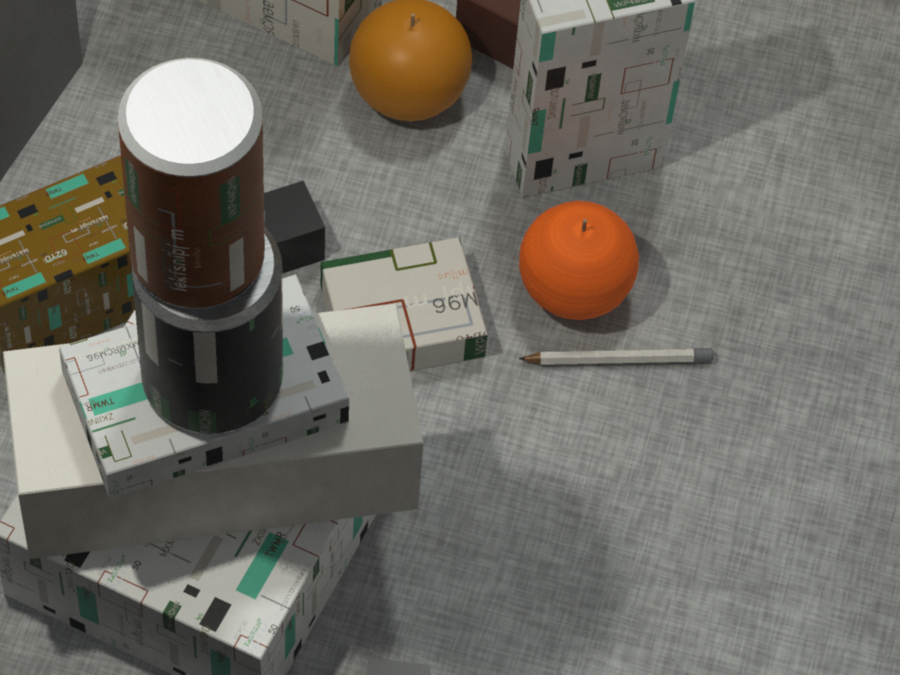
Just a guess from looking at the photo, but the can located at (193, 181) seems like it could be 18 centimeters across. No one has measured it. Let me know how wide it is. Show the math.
Distance ≈ 133.0 cm
Edge pixels: (124, 189), (263, 176)
Span in pixels = sqrt((263 - 124)^2 + (189 - 176)^2) = 140 px
Focal length ≈ 2880 px
Physical span = distance * span in pixels / focal length = 133.0 * 140 / 2880 = 6.5 cm
